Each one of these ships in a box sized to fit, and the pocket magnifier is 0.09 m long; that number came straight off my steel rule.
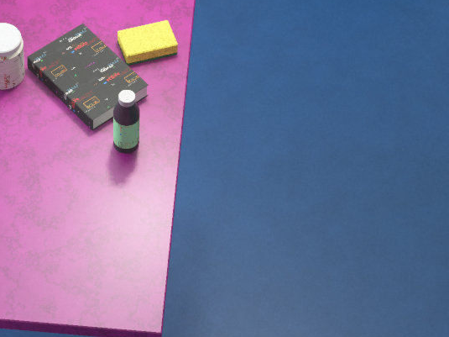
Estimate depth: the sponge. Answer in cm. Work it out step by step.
Physical span ≈ 10.8 cm
Edges: (120, 49), (174, 37)
Span in the image = sqrt((174 - 120)^2 + (49 - 37)^2) = 55 px
Focal length ≈ 1980 px
Distance from the camera = focal length * physical span / span in the image = 1980 * 10.8 / 55 = 388.8 cm
